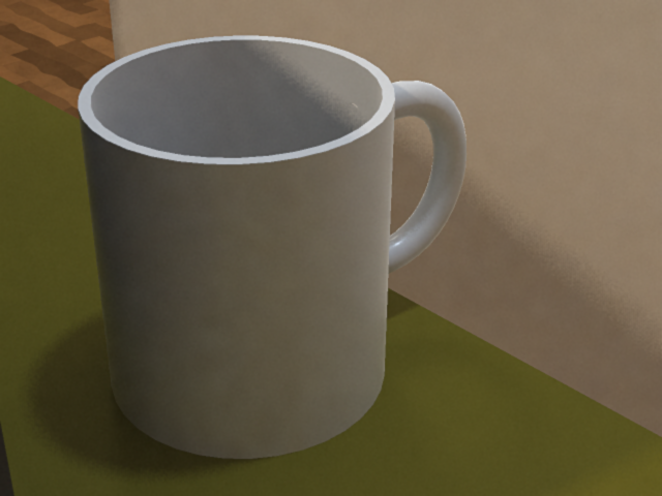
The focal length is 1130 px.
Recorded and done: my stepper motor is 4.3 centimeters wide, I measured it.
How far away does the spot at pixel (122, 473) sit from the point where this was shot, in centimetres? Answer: approx. 28.4cm
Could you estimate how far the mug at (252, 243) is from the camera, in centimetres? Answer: approx. 25.6cm
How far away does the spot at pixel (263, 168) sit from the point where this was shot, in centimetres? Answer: approx. 24.7cm
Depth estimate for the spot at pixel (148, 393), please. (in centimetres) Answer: approx. 28.8cm
